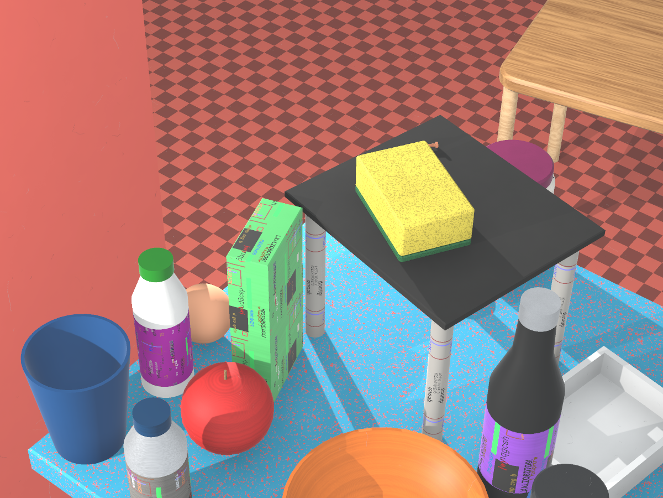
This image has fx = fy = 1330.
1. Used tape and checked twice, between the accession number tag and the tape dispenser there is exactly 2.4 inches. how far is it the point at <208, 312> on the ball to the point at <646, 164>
It's about 74.3 inches.
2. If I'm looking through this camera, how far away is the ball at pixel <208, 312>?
Approximately 48.6 inches.
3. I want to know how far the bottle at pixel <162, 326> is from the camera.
Close to 45.7 inches.
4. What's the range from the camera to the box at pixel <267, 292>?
Estimated at 44 inches.
